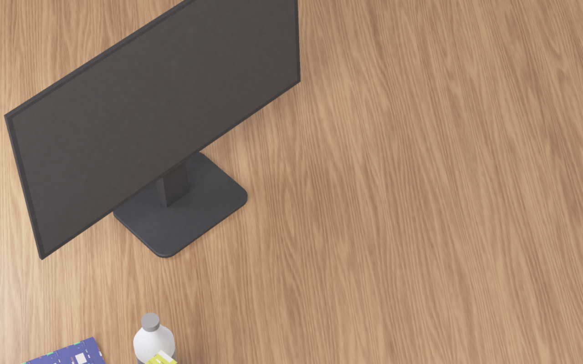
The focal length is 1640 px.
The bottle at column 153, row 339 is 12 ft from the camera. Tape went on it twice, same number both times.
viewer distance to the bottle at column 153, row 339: 12 ft
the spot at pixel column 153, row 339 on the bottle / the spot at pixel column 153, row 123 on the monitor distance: 2 ft
